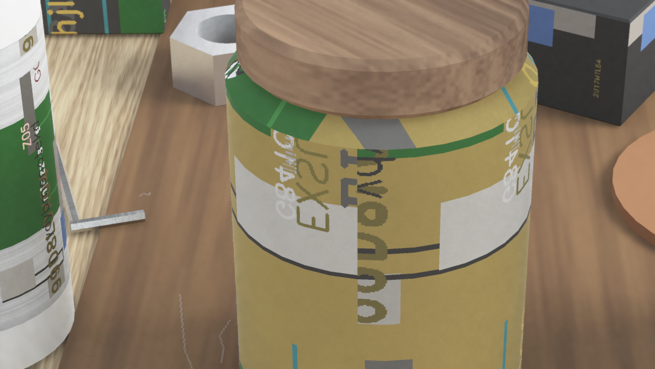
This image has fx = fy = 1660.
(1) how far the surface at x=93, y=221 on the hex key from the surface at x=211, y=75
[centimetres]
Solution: 8.8 cm
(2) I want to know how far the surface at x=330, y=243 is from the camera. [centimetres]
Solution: 38.7 cm
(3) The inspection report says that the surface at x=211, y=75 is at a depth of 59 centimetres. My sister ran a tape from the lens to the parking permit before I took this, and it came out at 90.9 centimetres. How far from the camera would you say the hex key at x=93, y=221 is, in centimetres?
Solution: 52.5 cm
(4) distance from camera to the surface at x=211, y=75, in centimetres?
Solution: 59 cm
